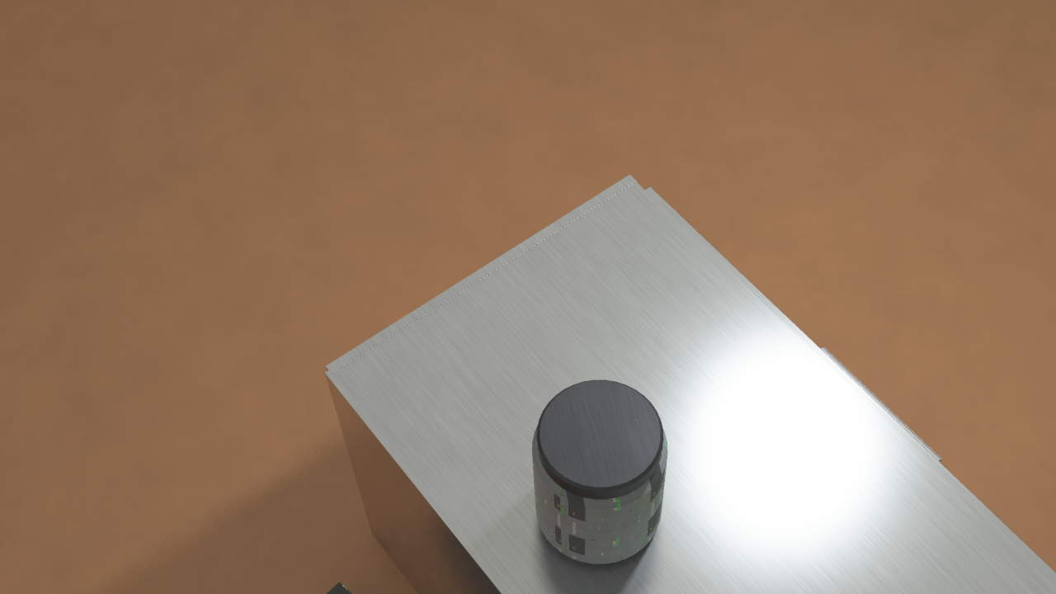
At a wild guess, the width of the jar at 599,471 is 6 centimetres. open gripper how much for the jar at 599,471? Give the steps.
Distance from the camera ≈ 90.1 cm
Edges: (533, 471), (665, 471)
Size in pixels = 665 - 533 = 132 px
Focal length ≈ 1420 px
Real size = distance from the camera * size in pixels / focal length = 90.1 * 132 / 1420 = 8.4 cm
